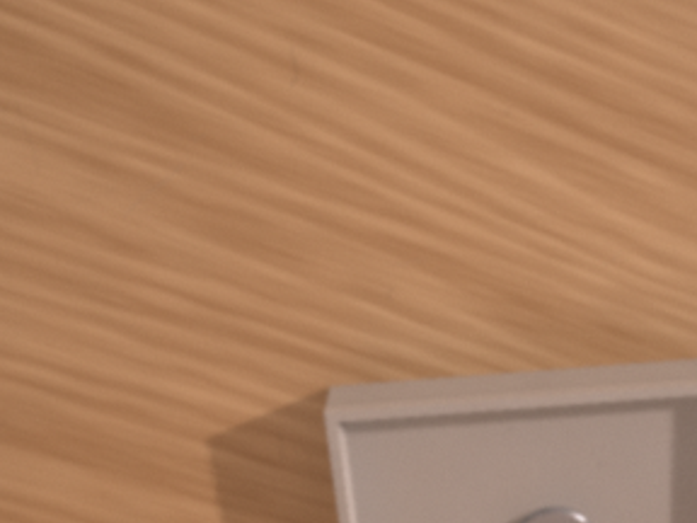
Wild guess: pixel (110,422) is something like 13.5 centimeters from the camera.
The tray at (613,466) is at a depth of 17.2 centimeters.
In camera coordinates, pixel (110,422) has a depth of 18.2 centimeters.
